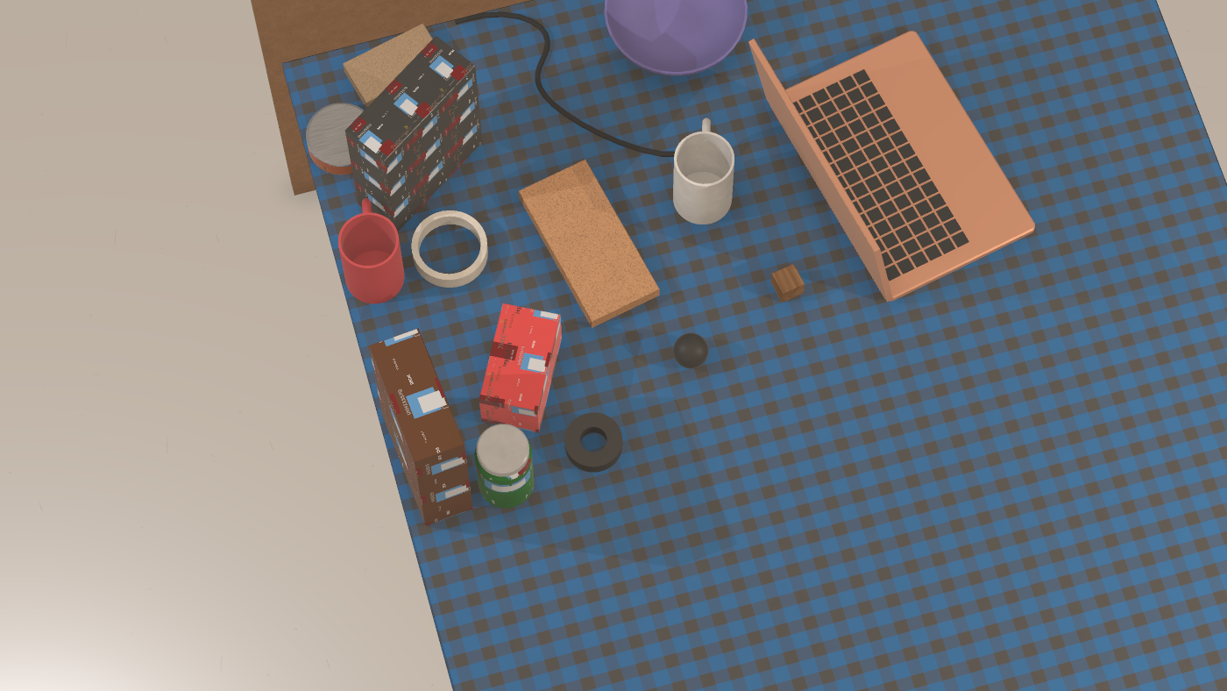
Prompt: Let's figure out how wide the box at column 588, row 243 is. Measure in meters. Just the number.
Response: 0.09

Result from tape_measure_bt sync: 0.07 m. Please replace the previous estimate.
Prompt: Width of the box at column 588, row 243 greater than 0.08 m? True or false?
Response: False.

